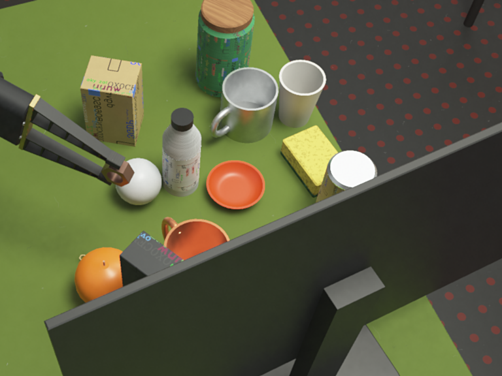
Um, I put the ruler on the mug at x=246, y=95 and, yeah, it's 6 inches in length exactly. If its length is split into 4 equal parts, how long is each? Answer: It works out to 1.5 inches.
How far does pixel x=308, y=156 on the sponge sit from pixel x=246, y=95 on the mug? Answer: As the crow flies, pixel x=246, y=95 on the mug to pixel x=308, y=156 on the sponge is 8.3 inches.
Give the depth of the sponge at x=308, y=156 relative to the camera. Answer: The sponge at x=308, y=156 has a depth from the camera of 60.5 inches.
